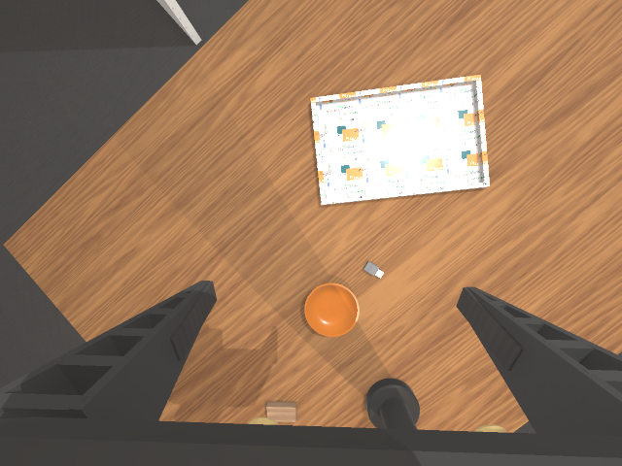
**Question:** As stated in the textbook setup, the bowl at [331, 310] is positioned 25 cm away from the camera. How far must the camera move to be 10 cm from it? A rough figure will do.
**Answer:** Going by the figure you gave, it's 15 cm.

